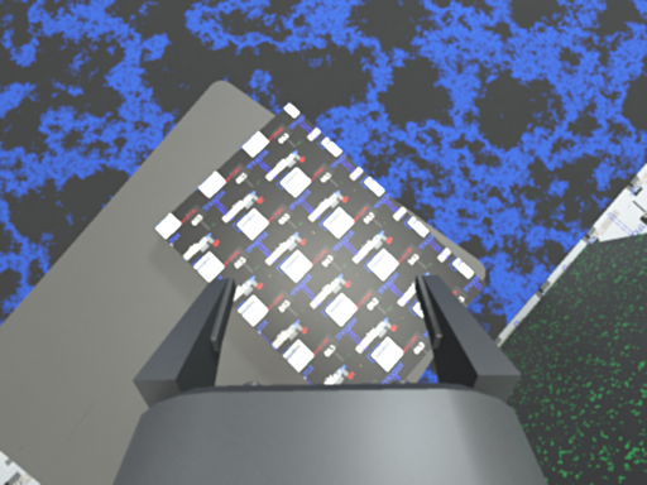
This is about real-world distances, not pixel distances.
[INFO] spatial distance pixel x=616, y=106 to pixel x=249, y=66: 14.8 in
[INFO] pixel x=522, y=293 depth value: 12.9 in
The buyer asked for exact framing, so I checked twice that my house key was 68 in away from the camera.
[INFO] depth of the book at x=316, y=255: 12 in
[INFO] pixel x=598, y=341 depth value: 28.8 in
